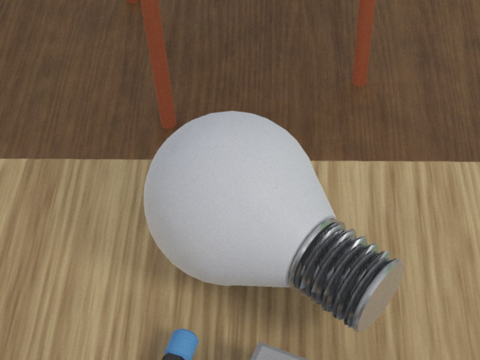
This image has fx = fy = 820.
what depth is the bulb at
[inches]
9.4

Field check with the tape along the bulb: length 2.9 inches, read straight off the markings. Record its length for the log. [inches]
2.9

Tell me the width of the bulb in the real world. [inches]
1.8

